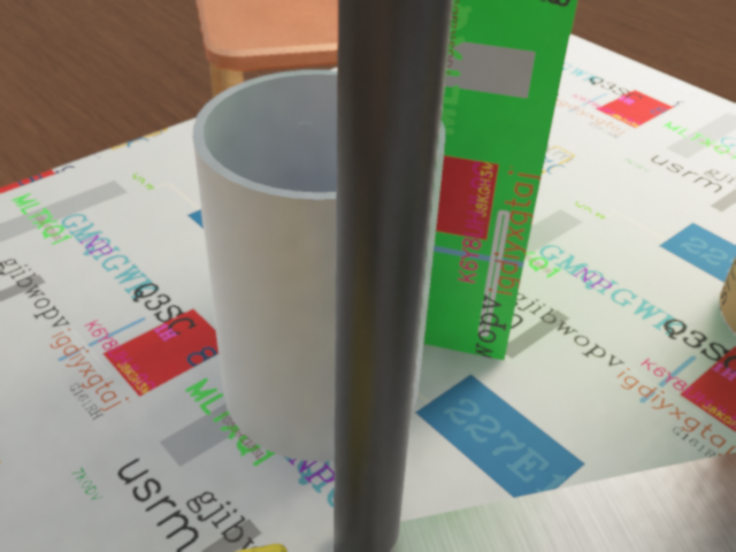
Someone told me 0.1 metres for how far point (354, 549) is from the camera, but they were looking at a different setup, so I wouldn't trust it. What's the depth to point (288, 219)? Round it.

0.21 metres

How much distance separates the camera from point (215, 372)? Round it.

0.3 metres

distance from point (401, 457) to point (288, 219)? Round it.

0.07 metres

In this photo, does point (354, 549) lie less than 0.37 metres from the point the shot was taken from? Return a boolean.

true

